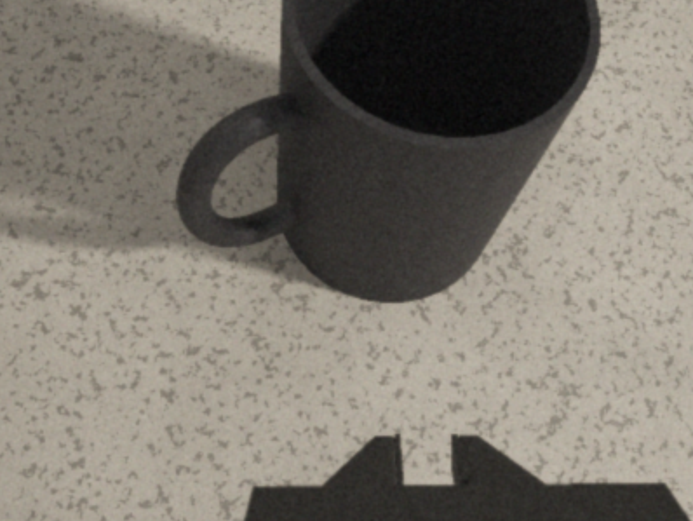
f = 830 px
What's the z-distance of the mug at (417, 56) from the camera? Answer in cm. Somewhere near 29.3 cm.
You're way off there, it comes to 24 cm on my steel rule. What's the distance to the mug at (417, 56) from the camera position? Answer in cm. 24 cm, as you mentioned.
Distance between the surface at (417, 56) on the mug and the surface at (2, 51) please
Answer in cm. Straight line: 13.3 cm.
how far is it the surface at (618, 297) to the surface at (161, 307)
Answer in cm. I get 13.8 cm.
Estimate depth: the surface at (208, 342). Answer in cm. The camera is 23.6 cm from the surface at (208, 342).
